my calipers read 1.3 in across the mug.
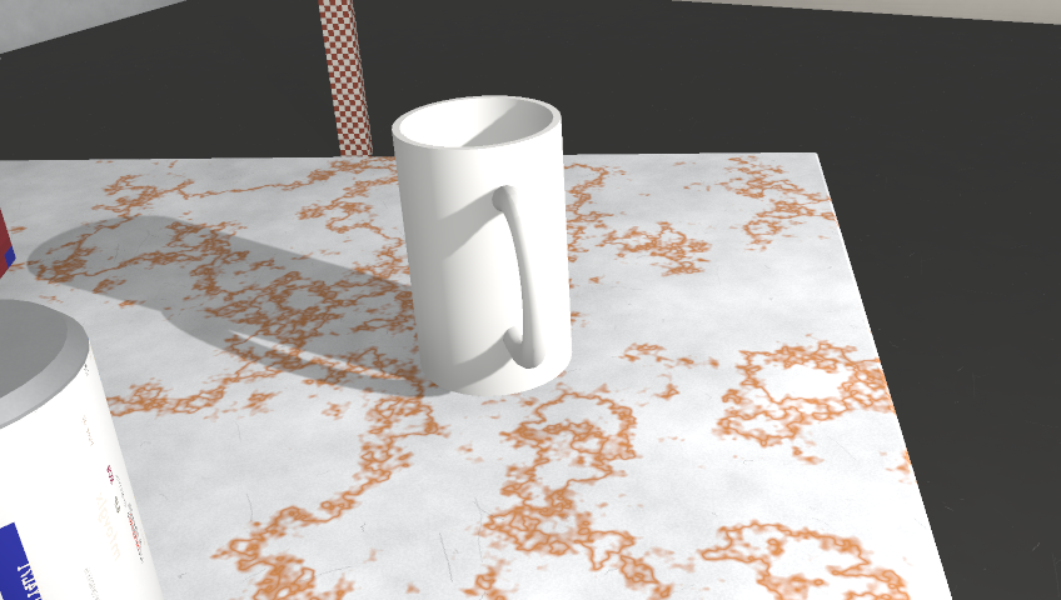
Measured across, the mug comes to 1.3 in.
